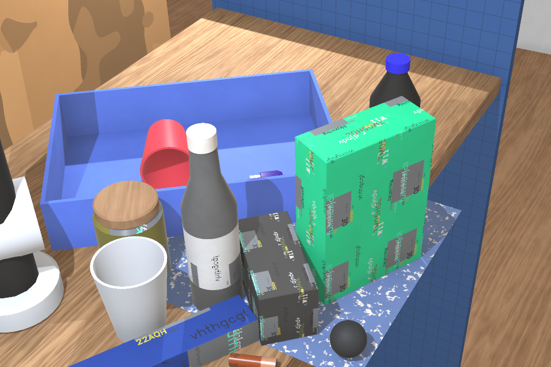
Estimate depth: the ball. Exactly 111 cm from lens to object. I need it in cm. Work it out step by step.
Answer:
Depth: about 111.0 cm (your figure)
So the depth is 111.0 cm.
